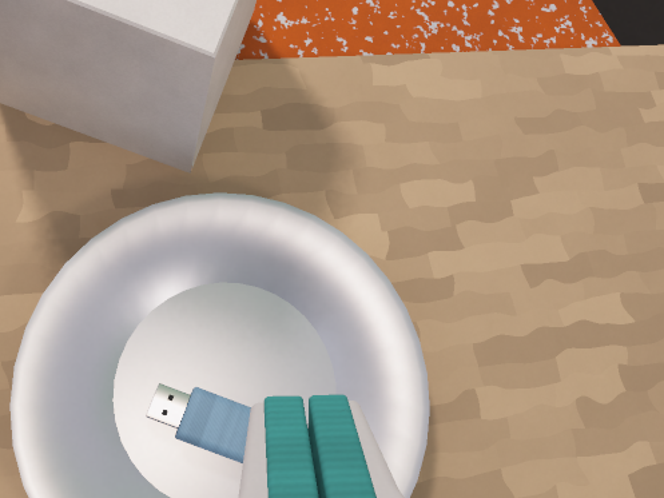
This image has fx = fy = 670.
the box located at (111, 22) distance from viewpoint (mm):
185
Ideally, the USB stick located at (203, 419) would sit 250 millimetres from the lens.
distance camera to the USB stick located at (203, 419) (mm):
228
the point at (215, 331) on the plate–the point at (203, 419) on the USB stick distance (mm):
34
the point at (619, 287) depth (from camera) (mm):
308
